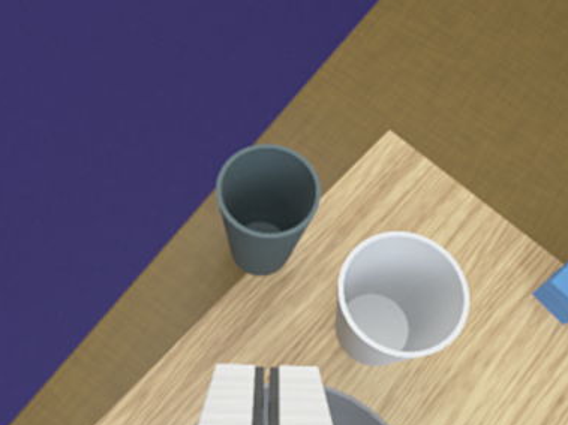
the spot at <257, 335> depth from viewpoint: 0.488 m.
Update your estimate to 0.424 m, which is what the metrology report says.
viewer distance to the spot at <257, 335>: 0.424 m.
